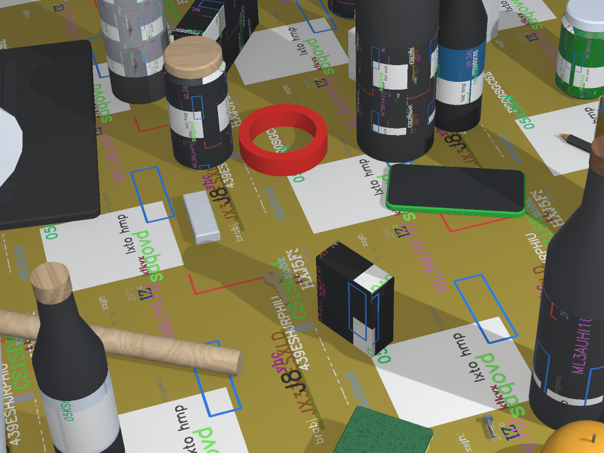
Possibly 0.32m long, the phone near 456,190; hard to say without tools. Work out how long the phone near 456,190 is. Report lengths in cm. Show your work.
Distance from the camera ≈ 139.1 cm
Edge pixels: (387, 186), (525, 194)
Apparent size = √((525 - 387)² + (194 - 186)²) = 138 px
Focal length ≈ 1290 px
True size = distance from the camera × apparent size / focal length = 139.1 × 138 / 1290 = 14.9 cm
